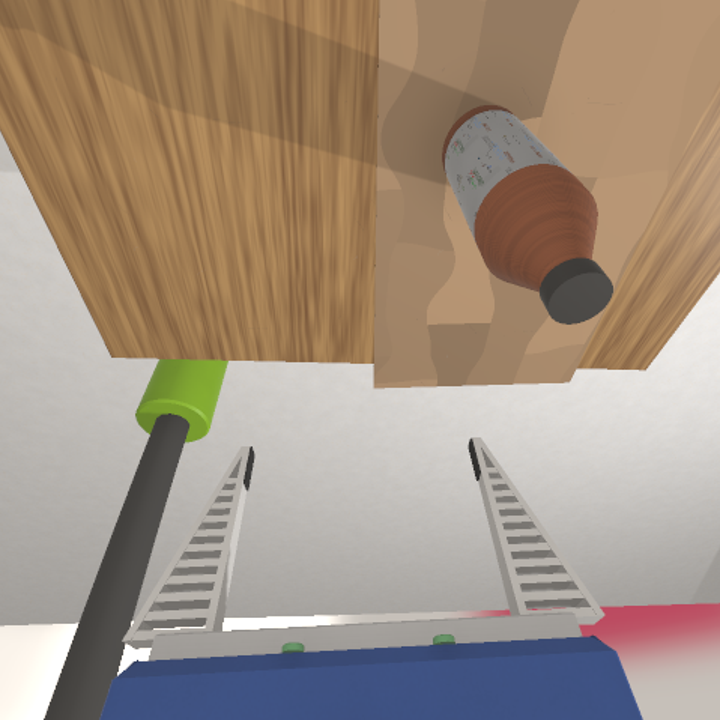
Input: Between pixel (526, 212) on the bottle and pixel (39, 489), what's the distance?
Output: About 112 inches.
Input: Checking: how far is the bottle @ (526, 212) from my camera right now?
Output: About 8.7 inches.
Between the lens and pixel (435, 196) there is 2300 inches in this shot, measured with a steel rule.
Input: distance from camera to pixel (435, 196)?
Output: Roughly 14.7 inches. The 2300 inches figure must have the wrong number or unit.
